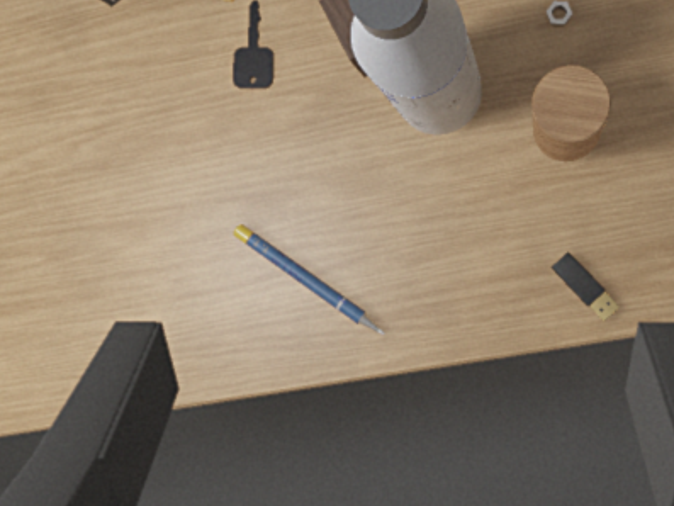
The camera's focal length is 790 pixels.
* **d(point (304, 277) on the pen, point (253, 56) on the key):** 14.1 centimetres.
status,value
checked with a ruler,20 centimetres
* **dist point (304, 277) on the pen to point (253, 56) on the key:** 20 centimetres.
